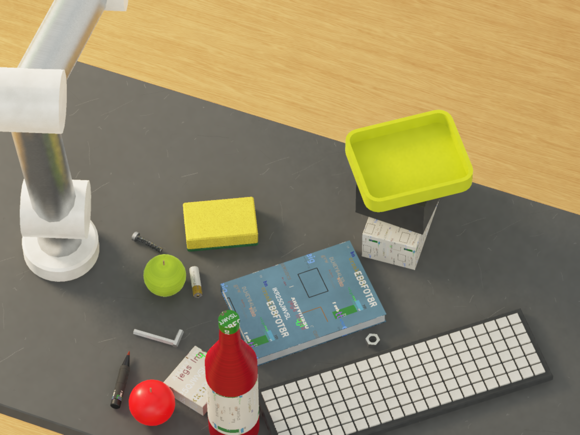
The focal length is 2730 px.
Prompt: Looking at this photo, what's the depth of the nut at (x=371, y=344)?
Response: 13.6 ft

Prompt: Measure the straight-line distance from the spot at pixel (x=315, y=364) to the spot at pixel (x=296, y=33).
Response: 4.7 ft

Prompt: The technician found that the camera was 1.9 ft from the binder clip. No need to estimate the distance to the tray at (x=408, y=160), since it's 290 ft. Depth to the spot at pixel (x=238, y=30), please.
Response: 17.9 ft

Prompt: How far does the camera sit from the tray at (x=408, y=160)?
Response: About 13.7 ft, going by the photo. Is 290 ft a typo?

